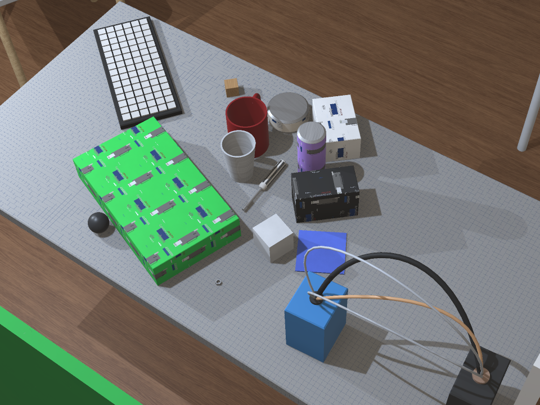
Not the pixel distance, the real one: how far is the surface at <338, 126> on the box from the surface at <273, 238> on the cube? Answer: 0.28 m
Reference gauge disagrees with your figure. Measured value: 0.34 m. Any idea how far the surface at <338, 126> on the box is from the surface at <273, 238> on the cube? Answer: 0.34 m
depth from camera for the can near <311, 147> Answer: 1.88 m
